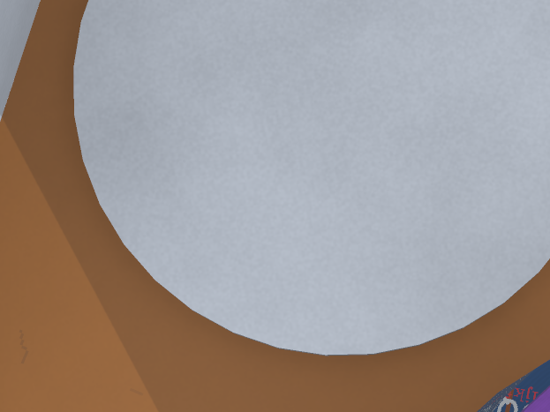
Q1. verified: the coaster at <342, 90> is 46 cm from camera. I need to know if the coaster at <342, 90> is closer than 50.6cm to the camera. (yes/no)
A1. Yes.

